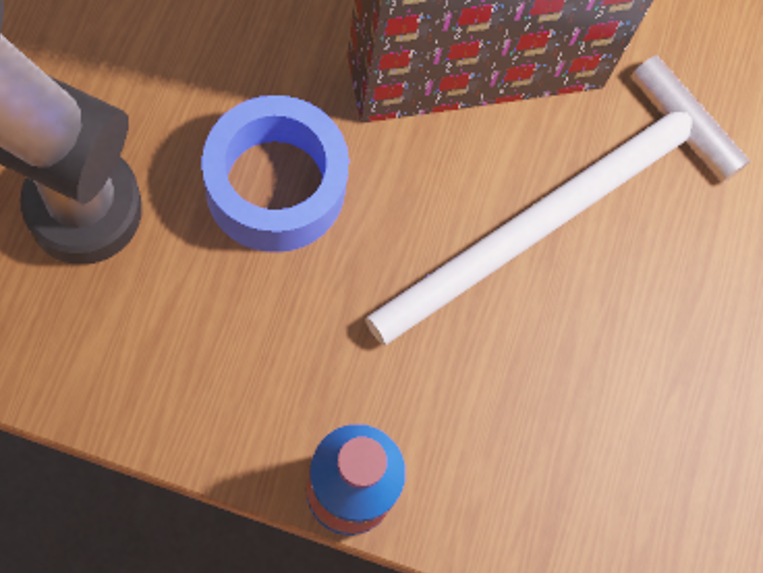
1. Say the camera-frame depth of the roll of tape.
96 centimeters
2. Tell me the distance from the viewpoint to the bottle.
77 centimeters
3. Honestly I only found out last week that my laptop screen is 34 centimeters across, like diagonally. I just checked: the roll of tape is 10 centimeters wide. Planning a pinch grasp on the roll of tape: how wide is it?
10 centimeters
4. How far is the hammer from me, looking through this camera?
89 centimeters
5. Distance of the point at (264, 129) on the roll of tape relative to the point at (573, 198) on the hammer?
23 centimeters
